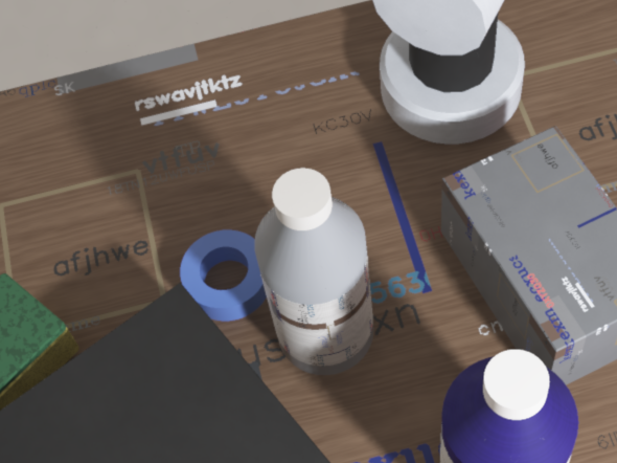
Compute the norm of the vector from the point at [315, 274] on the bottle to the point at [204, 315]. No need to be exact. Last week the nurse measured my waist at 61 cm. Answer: Approximately 11 cm.
